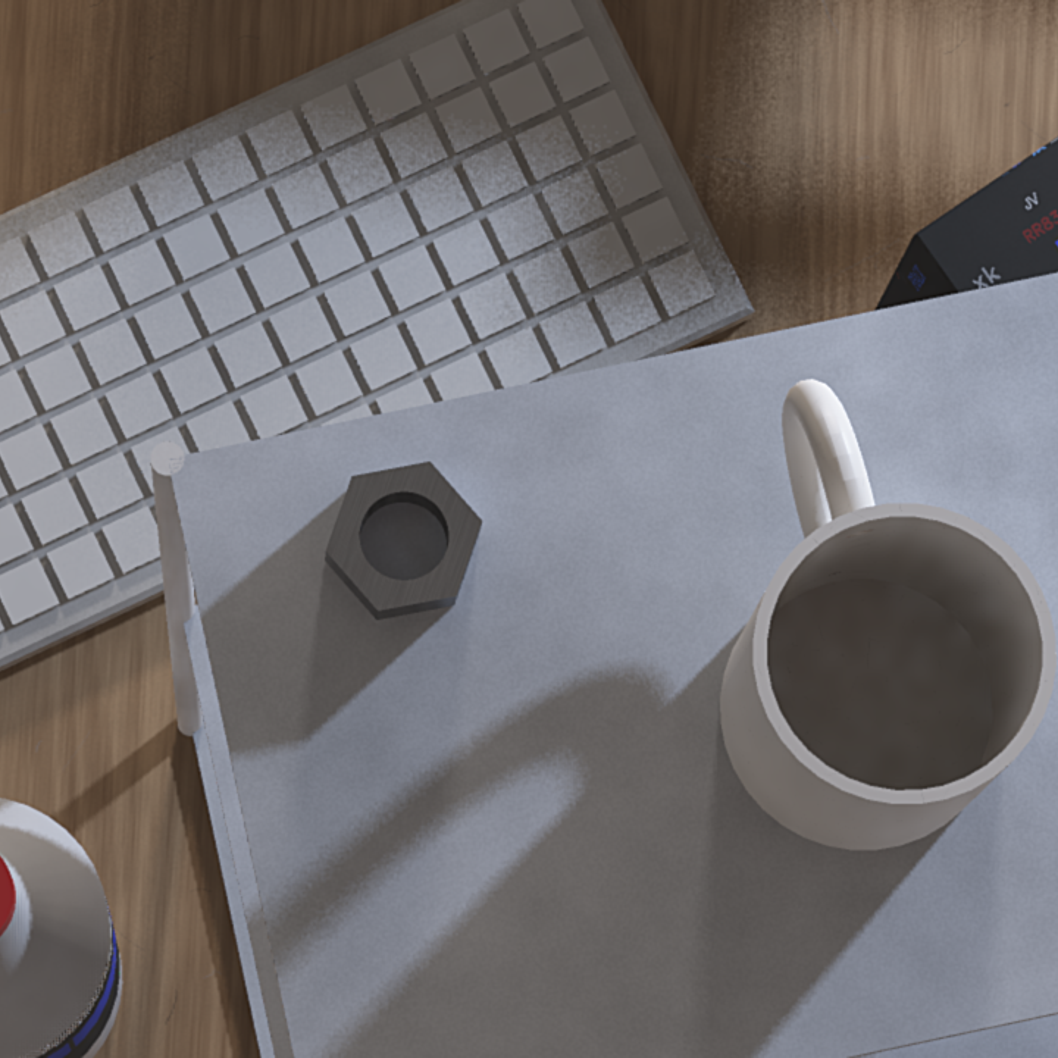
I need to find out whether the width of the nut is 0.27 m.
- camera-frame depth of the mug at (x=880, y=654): 1.55 m
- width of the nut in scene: 0.03 m
